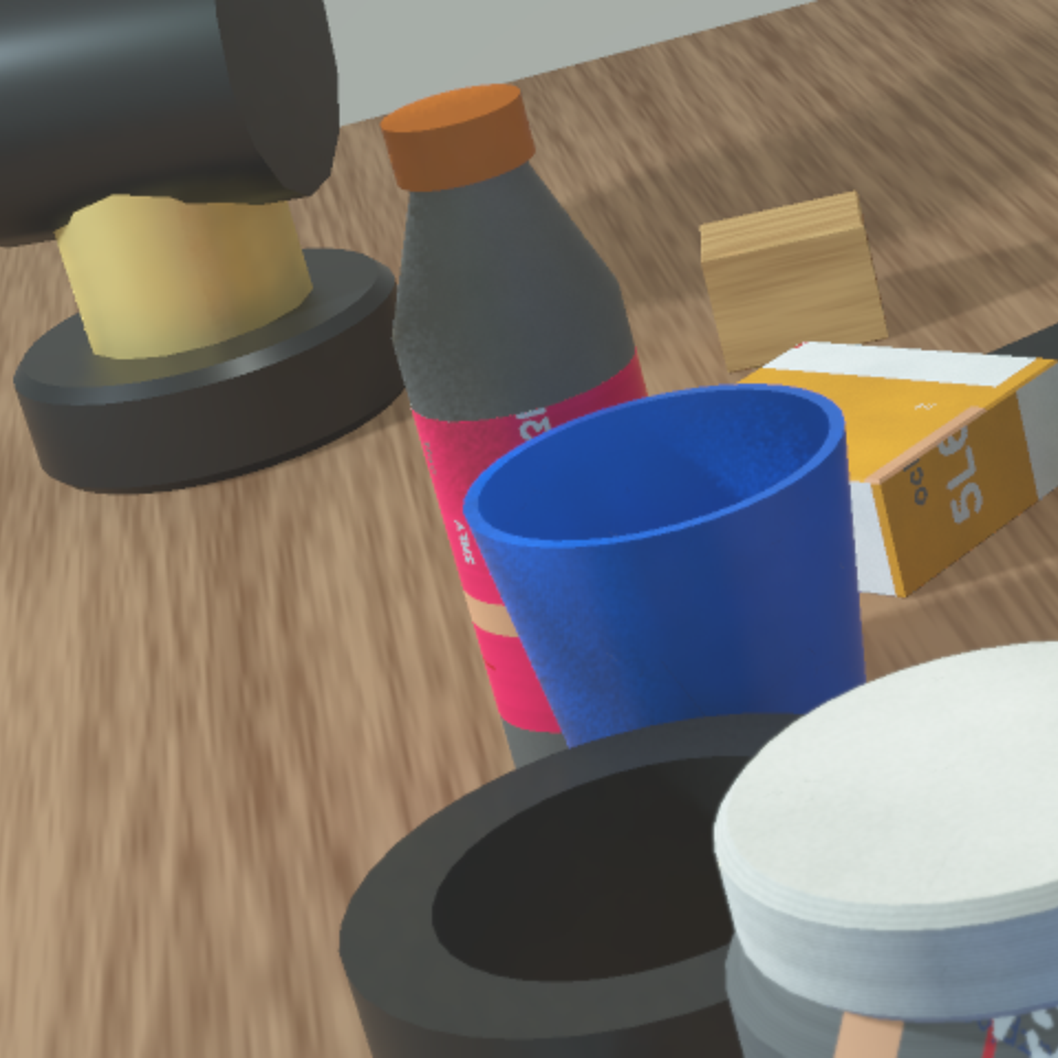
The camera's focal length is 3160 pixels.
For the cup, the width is 2.8 inches.
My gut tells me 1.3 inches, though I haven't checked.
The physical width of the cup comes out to 2.8 inches.
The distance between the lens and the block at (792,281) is 36.1 inches.
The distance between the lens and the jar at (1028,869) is 13.3 inches.
